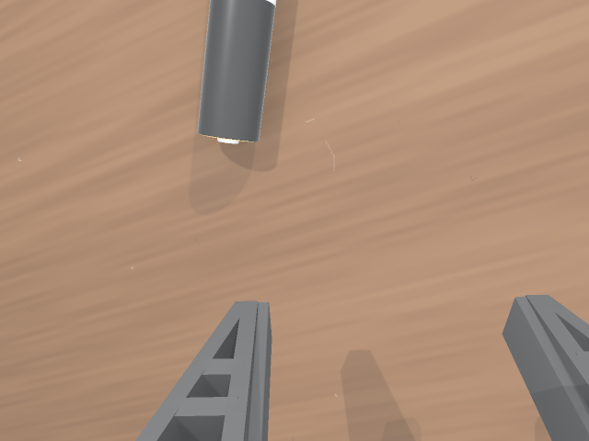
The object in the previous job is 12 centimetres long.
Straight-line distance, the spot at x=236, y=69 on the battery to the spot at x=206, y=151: 3.3 centimetres.
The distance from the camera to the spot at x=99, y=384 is 17.8 centimetres.
